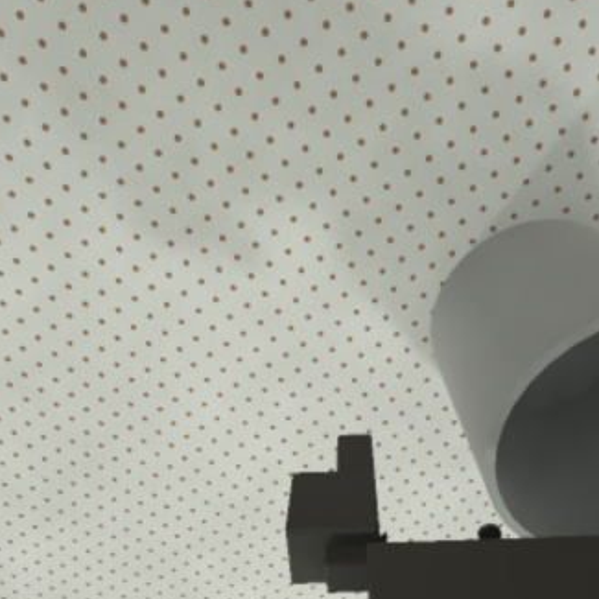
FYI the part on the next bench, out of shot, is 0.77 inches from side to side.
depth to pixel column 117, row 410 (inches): 9.4
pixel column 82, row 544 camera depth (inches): 10.6
